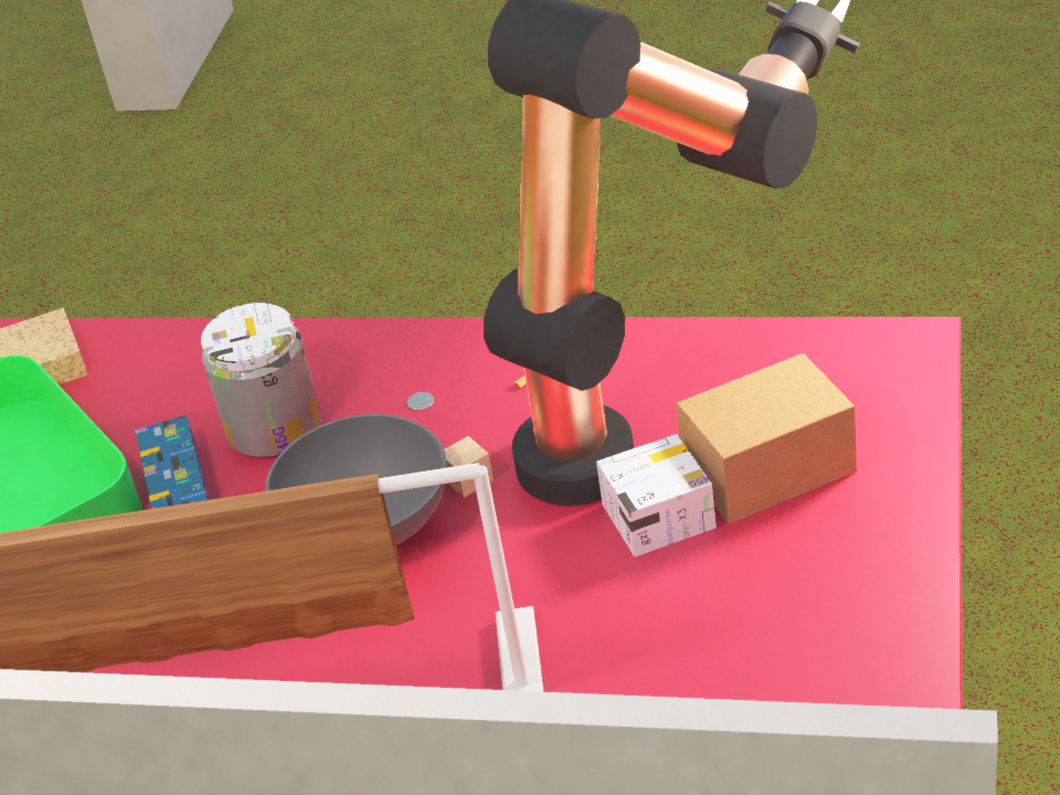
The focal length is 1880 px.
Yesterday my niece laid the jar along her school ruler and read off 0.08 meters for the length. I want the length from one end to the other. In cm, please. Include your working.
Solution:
True size ~ 8.0 cm (as stated)
Answer: 8.0 cm
